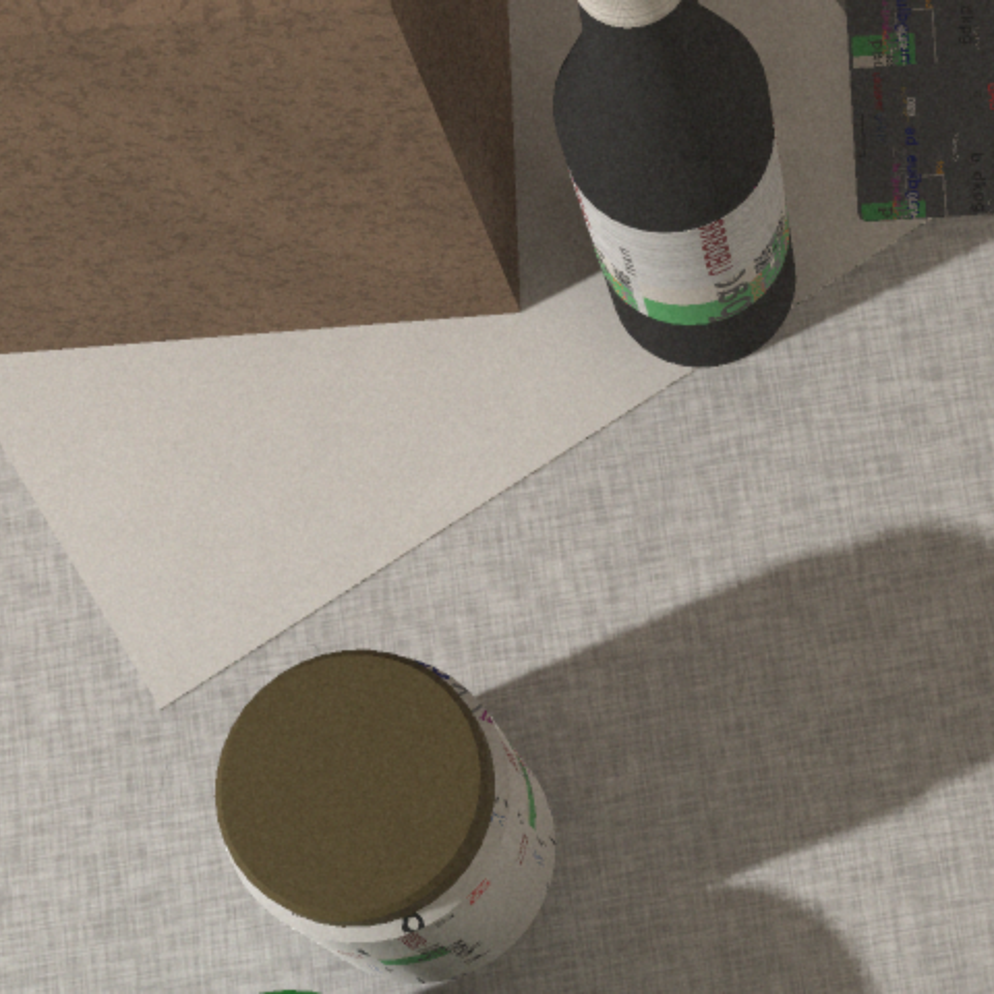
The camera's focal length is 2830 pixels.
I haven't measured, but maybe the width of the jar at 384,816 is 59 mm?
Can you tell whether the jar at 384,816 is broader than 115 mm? No
